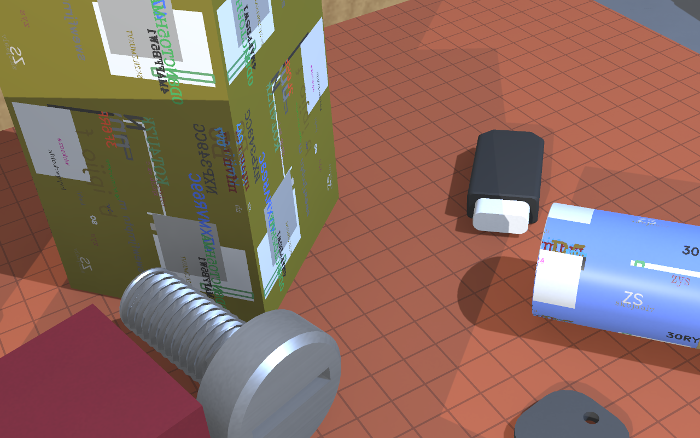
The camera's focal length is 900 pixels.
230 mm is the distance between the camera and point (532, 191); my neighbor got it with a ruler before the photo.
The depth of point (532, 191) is 230 mm.
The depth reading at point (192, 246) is 200 mm.
